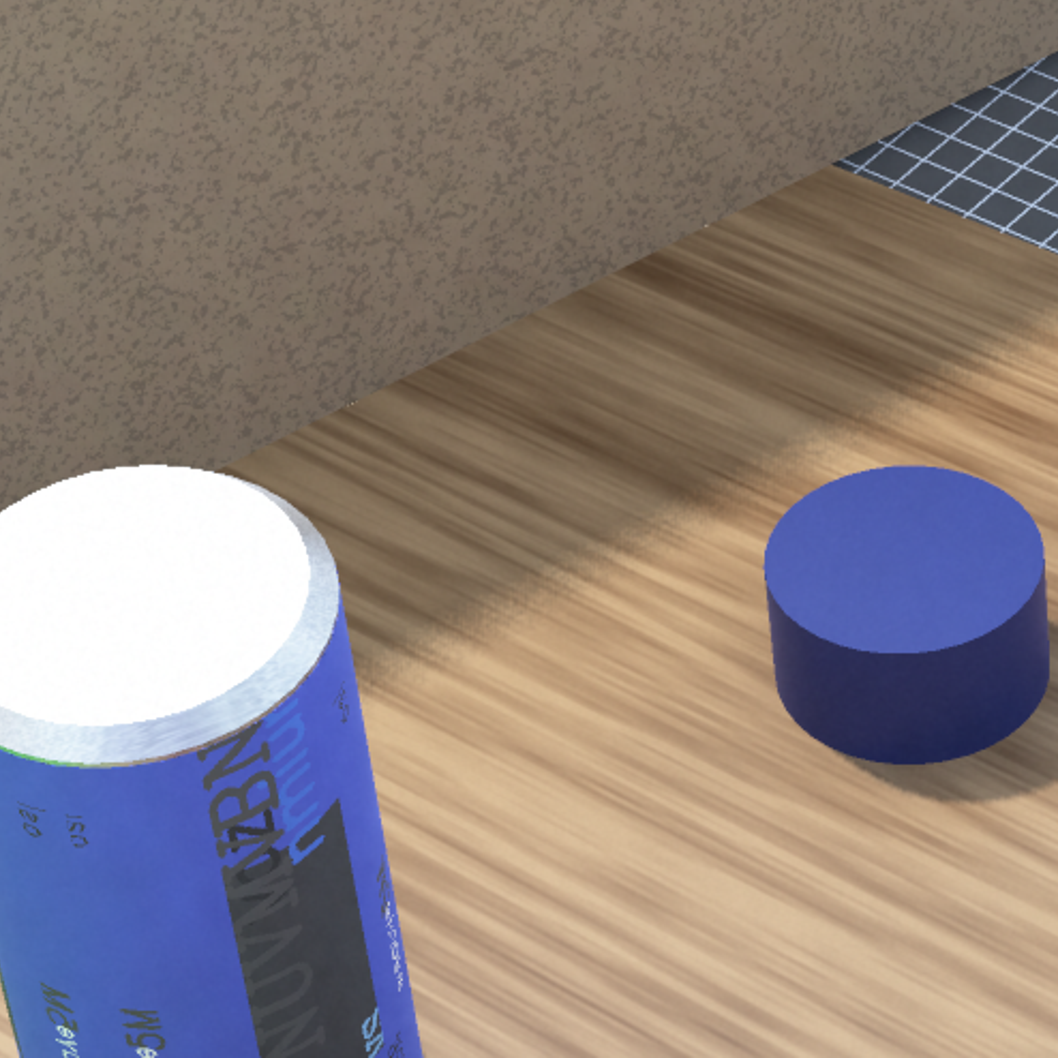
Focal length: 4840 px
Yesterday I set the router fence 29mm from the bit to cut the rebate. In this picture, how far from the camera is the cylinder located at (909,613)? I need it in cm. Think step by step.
True size ~ 4.7 cm
Edge pixels: (769, 622), (1045, 607)
Size in pixels = sqrt((1045 - 769)**2 + (622 - 607)**2) = 276 px
Depth = focal length * true size / size in pixels = 4840 * 4.7 / 276 = 82.4 cm
